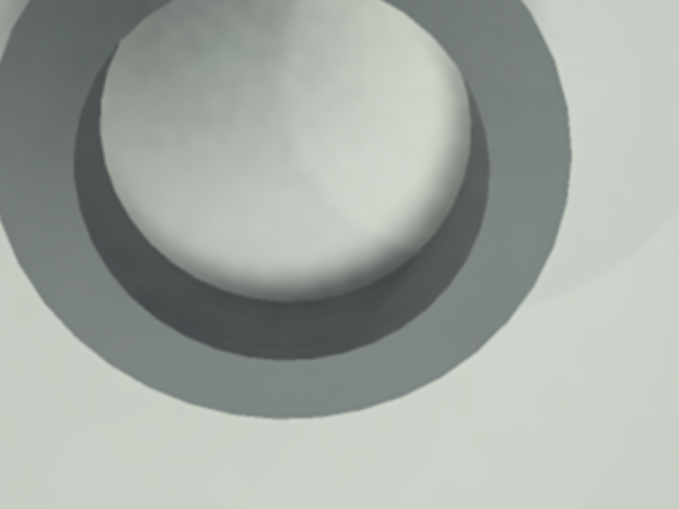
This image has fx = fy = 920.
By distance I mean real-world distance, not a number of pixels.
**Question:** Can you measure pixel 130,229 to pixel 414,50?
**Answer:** Roughly 7 cm.

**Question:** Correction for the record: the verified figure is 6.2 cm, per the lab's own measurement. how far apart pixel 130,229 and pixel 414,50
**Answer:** 6.2 cm

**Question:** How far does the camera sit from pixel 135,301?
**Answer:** It's 16.2 cm away.

